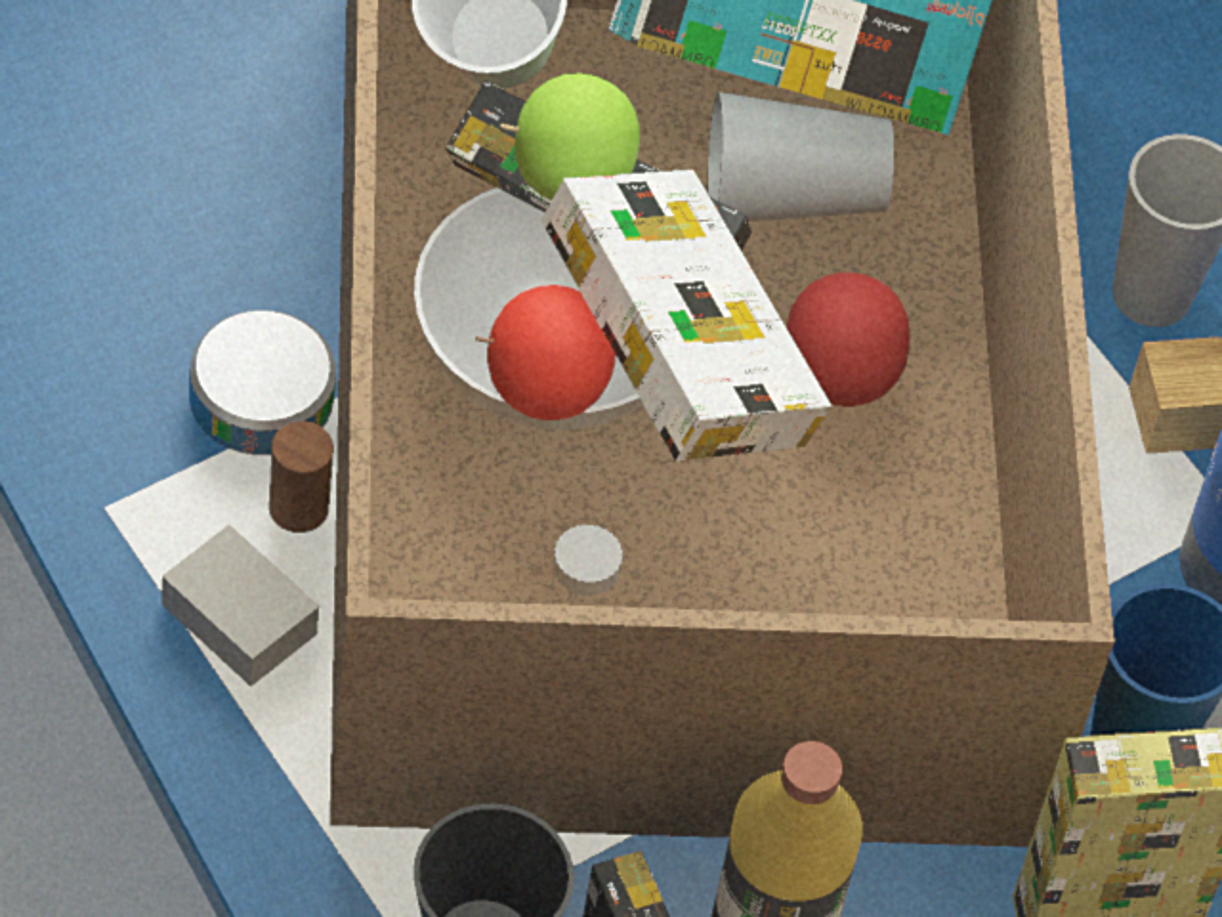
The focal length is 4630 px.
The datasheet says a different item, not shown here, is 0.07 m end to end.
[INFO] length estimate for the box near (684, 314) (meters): 0.18
